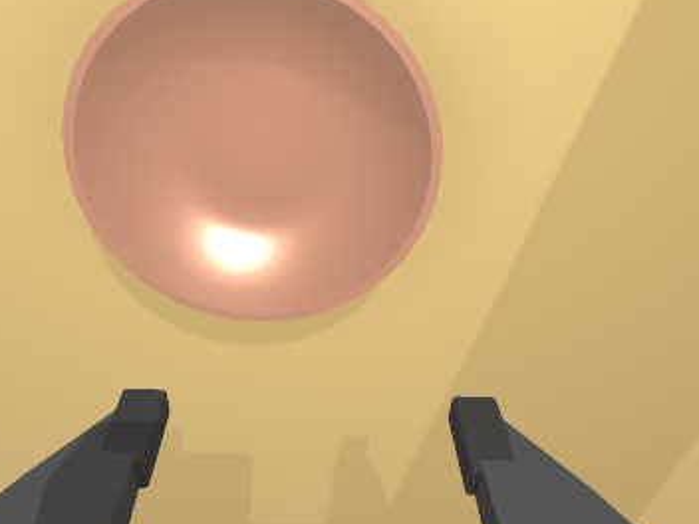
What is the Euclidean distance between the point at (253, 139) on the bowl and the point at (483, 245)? Approximately 8.8 cm
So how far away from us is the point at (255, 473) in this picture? Approximately 26.8 cm
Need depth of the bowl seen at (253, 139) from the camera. Approximately 18.3 cm
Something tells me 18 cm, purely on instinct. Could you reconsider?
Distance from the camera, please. Approximately 18.3 cm
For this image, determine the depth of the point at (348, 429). Approximately 25.6 cm
